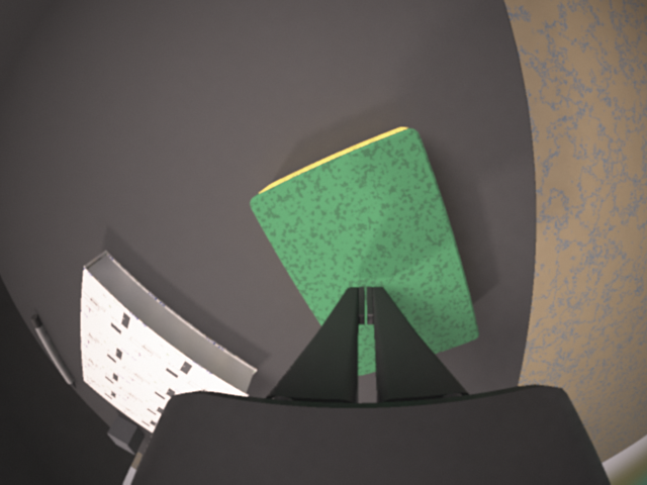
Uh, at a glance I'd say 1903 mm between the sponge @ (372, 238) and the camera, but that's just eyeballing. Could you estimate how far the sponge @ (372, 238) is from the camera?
112 mm
